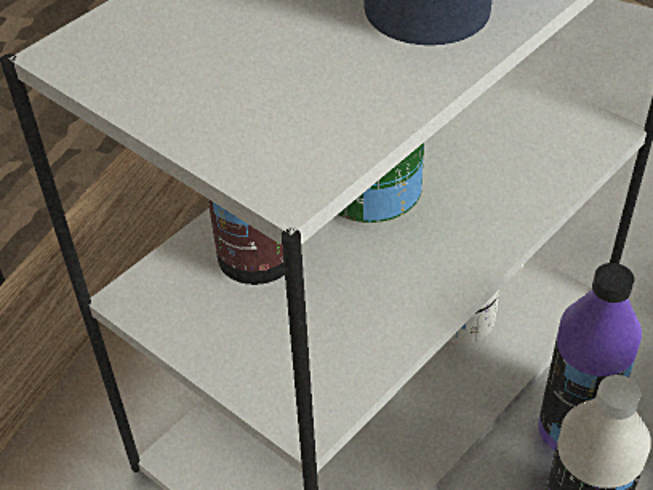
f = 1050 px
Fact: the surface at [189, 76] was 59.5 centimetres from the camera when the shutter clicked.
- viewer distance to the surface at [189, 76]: 59.5 centimetres
